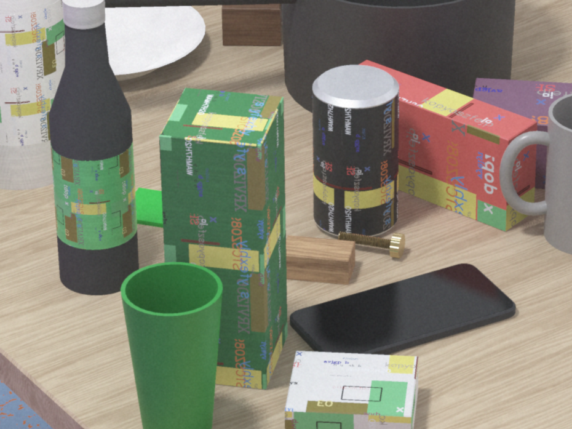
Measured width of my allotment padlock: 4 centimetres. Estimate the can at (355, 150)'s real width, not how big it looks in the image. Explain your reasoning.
Depth ≈ 205.9 cm
Endpoints: (313, 151), (398, 151)
Apparent span = 398 - 313 = 85 px
Focal length ≈ 2700 px
Actual span = depth × apparent span / focal length = 205.9 × 85 / 2700 = 6.5 cm
